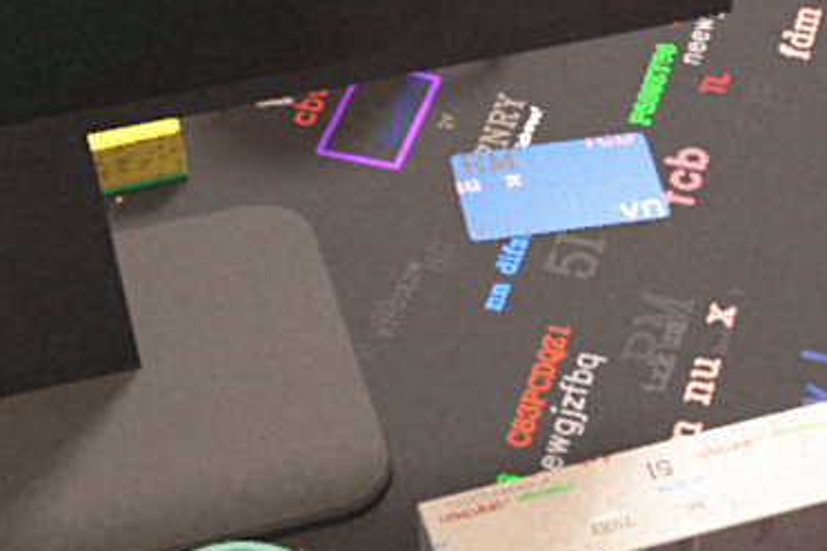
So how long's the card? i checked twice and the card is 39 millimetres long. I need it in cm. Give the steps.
Real size ≈ 3.9 cm (from the question)
No estimate is needed, so the answer is 3.9 cm.
